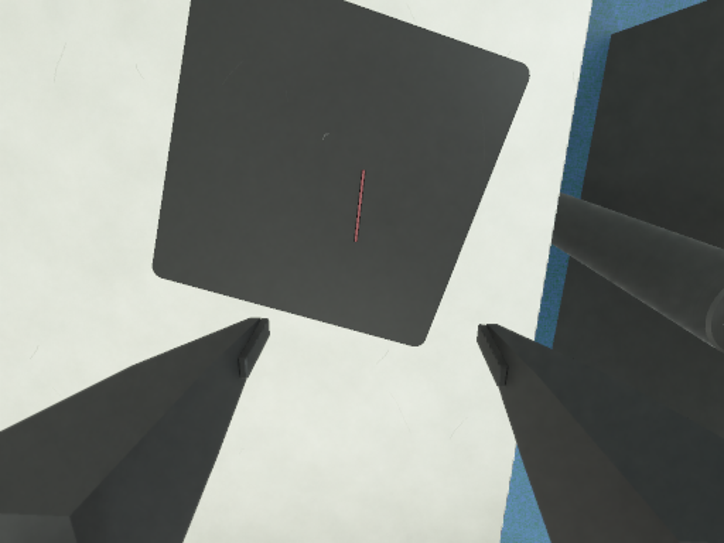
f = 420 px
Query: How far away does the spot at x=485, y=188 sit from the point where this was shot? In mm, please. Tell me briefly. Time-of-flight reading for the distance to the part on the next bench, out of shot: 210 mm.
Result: Depth: 372 mm.
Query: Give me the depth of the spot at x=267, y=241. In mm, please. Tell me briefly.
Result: 388 mm, roughly.
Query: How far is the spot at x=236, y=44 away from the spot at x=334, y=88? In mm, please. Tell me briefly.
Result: Looks like 83 mm.
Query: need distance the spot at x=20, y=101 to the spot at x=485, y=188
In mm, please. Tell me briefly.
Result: I get 398 mm.
